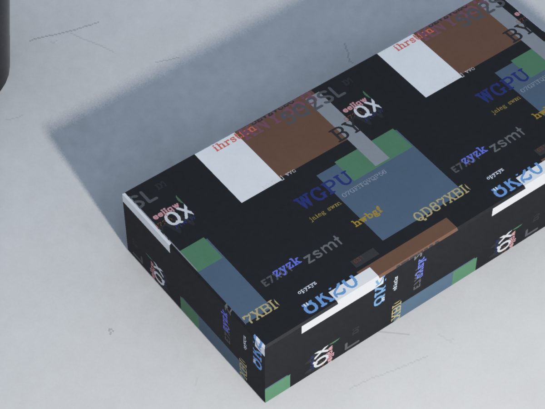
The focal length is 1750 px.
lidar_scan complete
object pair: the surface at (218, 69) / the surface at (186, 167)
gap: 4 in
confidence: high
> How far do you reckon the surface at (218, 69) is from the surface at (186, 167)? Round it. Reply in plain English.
Going straight from the surface at (218, 69) to the surface at (186, 167) covers 4 in.
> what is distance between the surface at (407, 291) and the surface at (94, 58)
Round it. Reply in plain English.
Straight-line distance, the surface at (407, 291) to the surface at (94, 58): 8 in.
